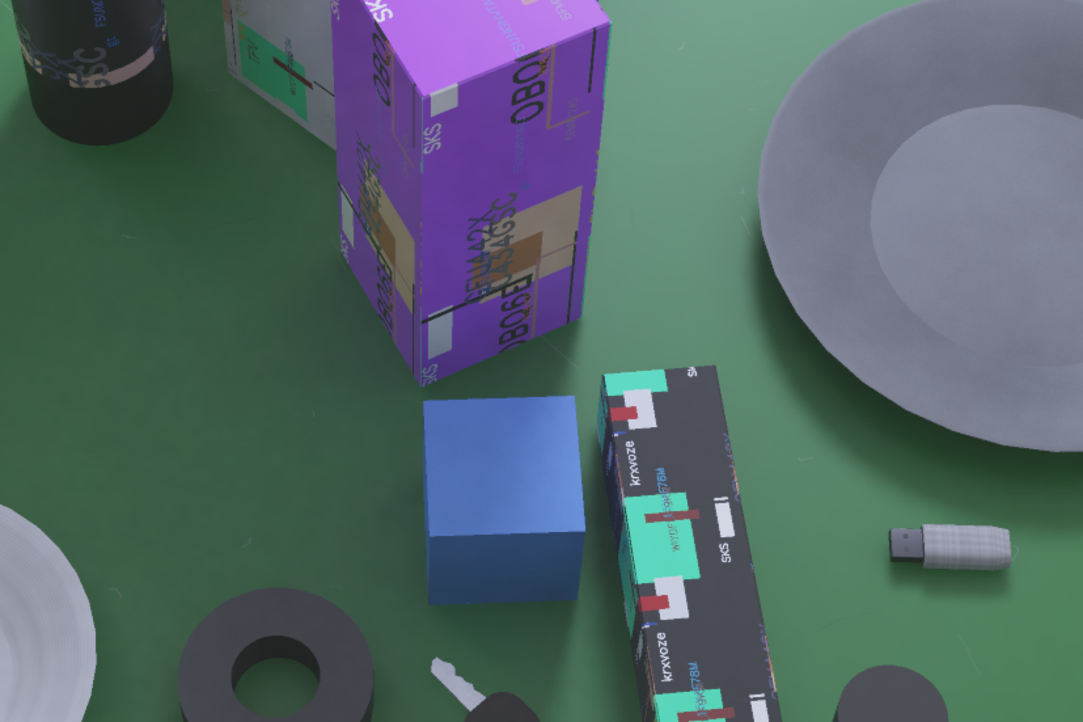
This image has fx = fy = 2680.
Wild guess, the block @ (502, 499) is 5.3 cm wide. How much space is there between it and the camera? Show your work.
Real size: about 5.6 cm
Opposite edges: (425, 502), (582, 497)
Apparent size = sqrt((582 - 425)^2 + (502 - 497)^2) = 157 px
Depth = focal length * real size / apparent size = 2680 * 5.6 / 157 = 95.6 cm
